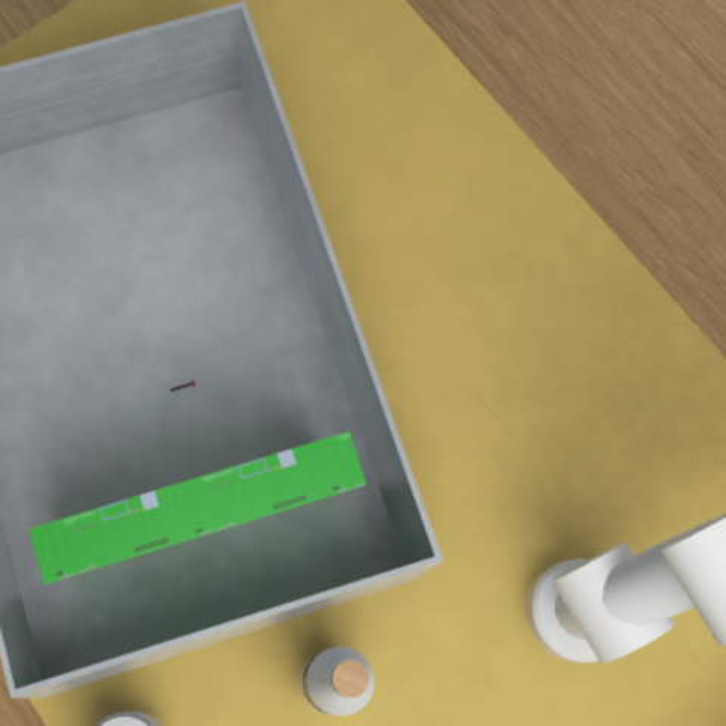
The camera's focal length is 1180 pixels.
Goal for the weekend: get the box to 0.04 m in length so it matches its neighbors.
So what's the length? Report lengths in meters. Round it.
approx. 0.29 m

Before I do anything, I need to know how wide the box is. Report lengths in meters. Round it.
approx. 0.05 m

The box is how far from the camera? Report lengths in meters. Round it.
approx. 1.03 m

